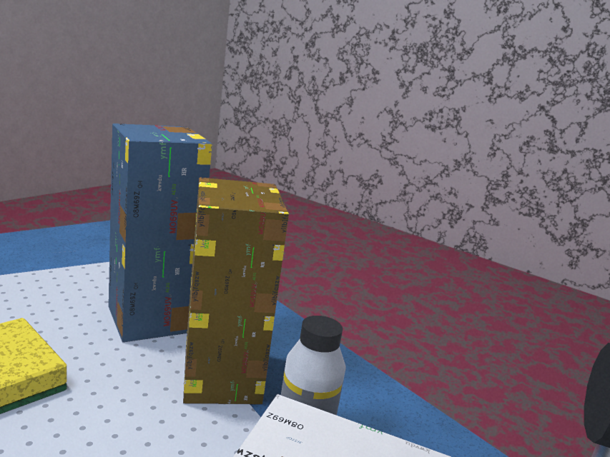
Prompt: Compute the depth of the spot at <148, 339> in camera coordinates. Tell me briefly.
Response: Its depth is about 530 millimeters.

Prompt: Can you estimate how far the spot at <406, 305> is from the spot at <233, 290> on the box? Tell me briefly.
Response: 2332 millimeters

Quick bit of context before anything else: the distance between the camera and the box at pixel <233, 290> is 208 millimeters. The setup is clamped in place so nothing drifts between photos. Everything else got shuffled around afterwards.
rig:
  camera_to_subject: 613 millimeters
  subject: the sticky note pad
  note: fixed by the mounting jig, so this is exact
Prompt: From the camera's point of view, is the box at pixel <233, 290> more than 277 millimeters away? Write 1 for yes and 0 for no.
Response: 0

